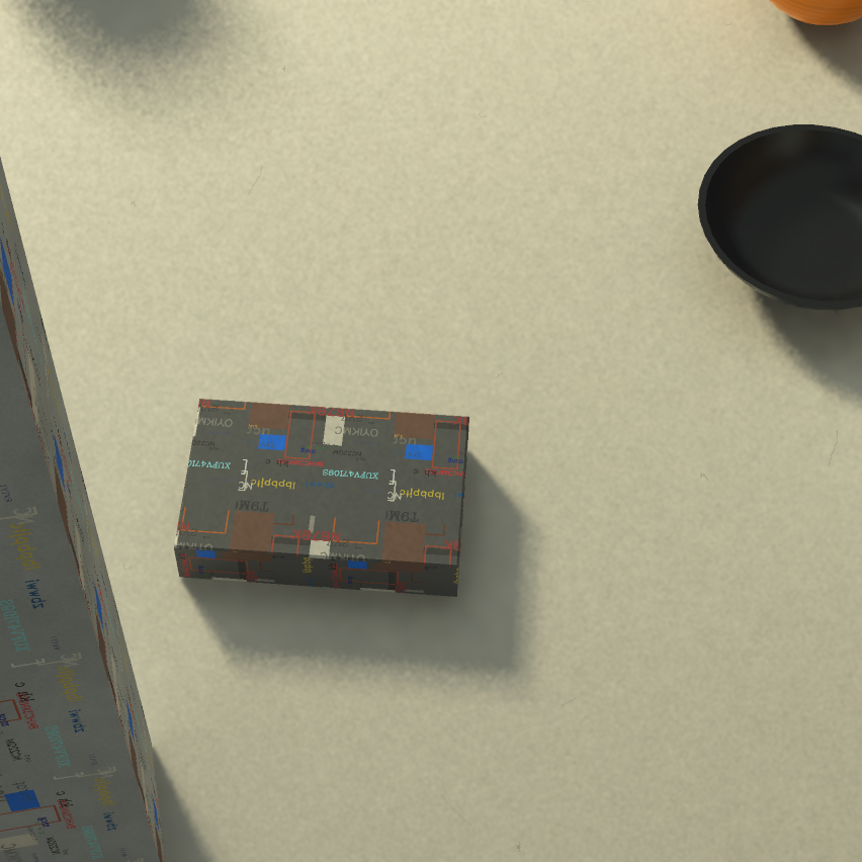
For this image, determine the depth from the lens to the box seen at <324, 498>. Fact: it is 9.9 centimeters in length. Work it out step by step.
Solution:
Real size: about 9.9 cm (given)
Edges: (184, 486), (463, 506)
Apparent size = sqrt((463 - 184)^2 + (506 - 486)^2) = 280 px
Focal length: about 1840 px
Distance from the camera = focal length * real size / apparent size = 1840 * 9.9 / 280 = 65.1 cm
